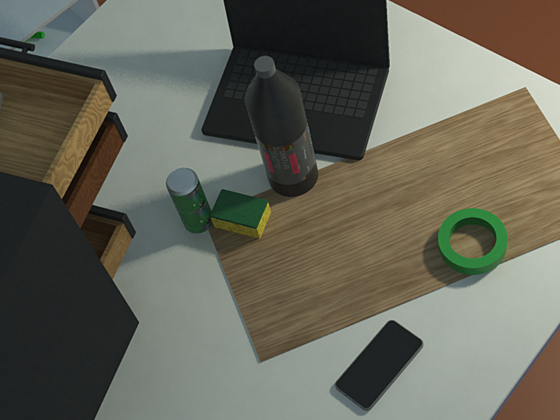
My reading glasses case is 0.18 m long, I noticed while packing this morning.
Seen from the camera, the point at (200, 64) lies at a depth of 2 m.
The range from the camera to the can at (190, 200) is 1.7 m.
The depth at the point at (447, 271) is 1.7 m.
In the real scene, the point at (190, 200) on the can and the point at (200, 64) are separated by 0.4 m, point to point.
